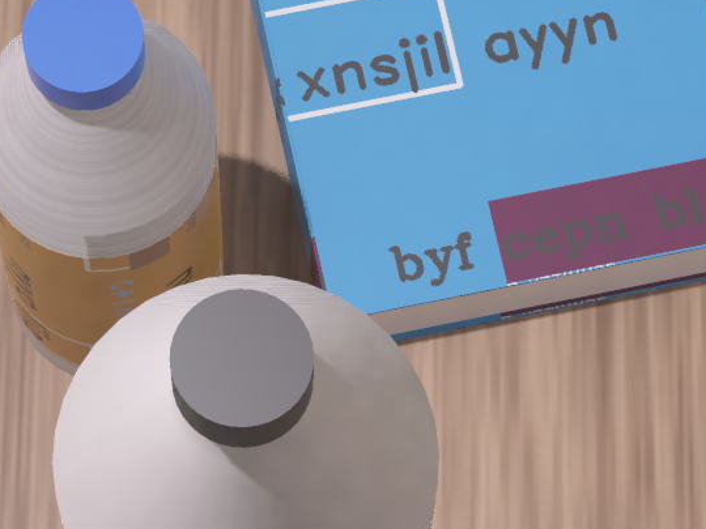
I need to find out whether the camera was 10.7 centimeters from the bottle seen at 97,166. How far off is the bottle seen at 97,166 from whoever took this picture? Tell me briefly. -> It's about 94.7 centimeters away.
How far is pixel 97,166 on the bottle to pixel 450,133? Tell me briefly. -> Straight line: 16.8 centimeters.
